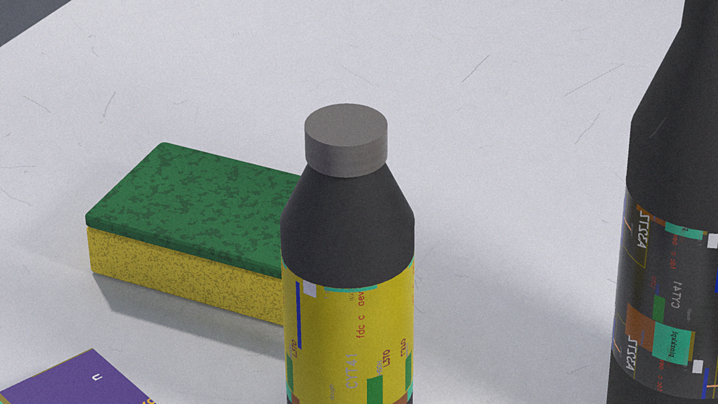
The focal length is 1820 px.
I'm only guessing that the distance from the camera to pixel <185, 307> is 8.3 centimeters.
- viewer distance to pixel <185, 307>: 78.9 centimeters.
